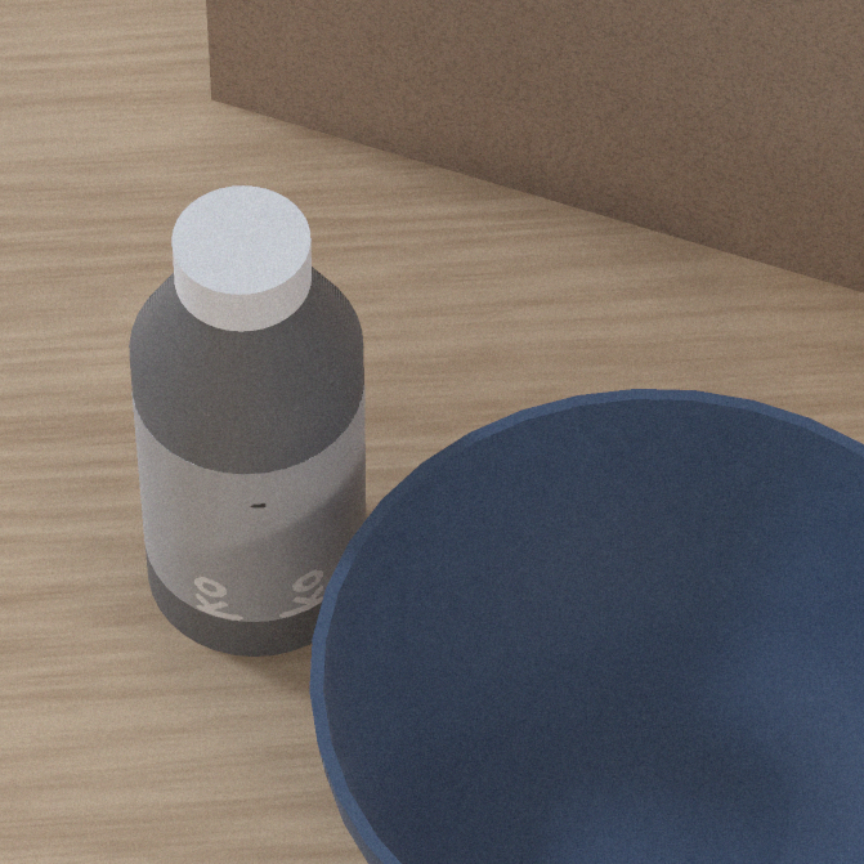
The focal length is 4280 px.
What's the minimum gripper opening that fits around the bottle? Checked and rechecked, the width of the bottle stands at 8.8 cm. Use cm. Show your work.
Actual size = 8.8 cm (from the question)
There's nothing to calculate: the width is 8.8 cm.
